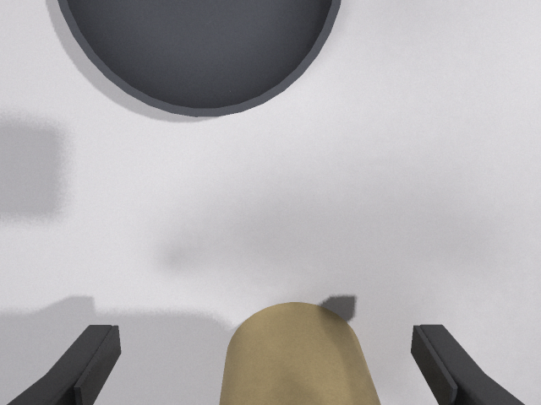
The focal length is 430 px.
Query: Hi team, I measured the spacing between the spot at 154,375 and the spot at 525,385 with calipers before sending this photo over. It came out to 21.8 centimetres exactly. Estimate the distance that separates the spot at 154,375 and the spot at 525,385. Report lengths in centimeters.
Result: 21.8 cm
